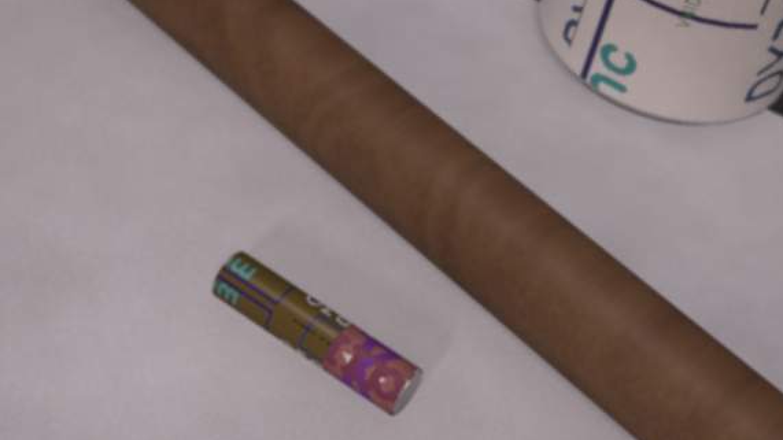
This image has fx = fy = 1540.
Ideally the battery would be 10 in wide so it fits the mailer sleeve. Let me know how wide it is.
0.4 in

